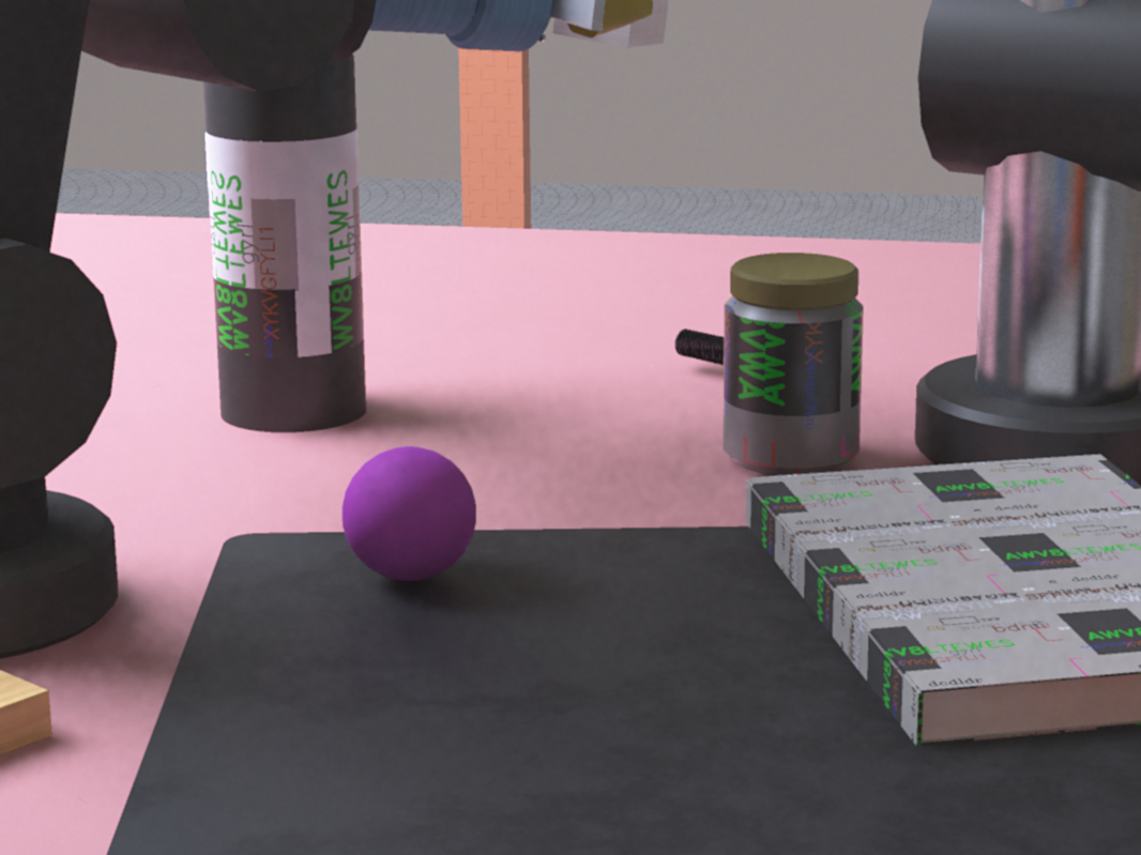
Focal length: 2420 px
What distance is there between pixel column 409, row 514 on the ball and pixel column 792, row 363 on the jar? Looks like 9.3 inches.
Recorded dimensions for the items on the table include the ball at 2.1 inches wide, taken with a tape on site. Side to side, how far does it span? No need to estimate: it's 2.1 inches.
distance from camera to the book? That's 36.2 inches.
